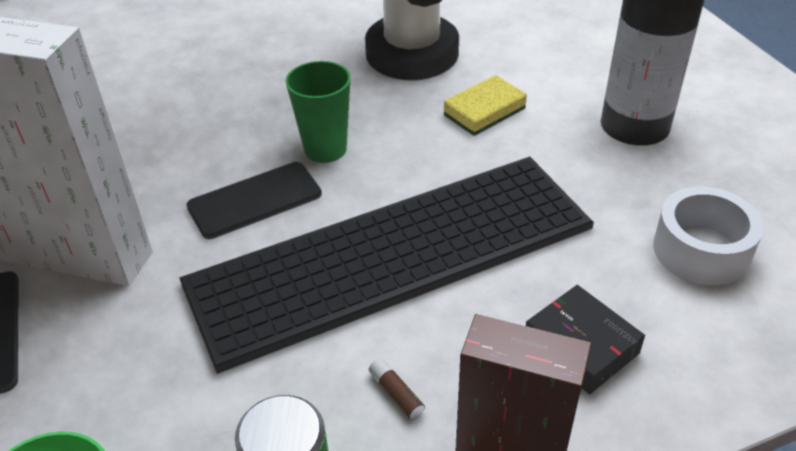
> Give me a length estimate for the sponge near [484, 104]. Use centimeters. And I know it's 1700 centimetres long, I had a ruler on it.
Roughly 9.9 centimetres. The 1700 centimetres figure must have the wrong number or unit.
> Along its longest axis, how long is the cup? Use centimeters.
around 12.1 centimetres
